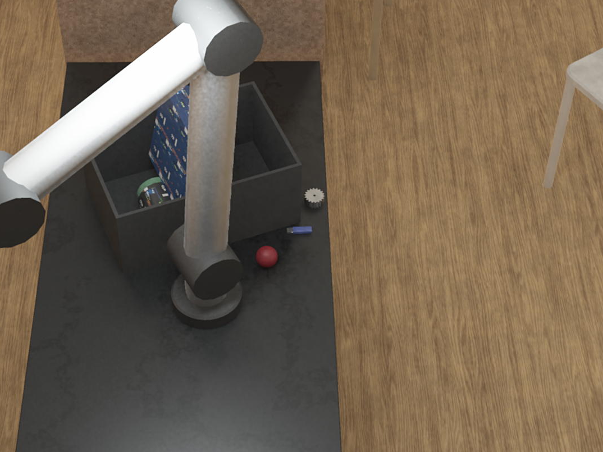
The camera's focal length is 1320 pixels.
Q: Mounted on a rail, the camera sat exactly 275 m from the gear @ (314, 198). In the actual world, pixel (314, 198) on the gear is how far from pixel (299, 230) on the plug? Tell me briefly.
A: Somewhere around 9 cm.
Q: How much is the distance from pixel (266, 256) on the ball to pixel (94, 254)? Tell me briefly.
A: I'd say 35 cm.
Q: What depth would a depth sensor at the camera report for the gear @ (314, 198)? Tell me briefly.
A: It looks closer to 275 cm, so I'd double-check that 275 m.
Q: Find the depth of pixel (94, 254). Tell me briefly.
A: It's roughly 266 cm from the lens.
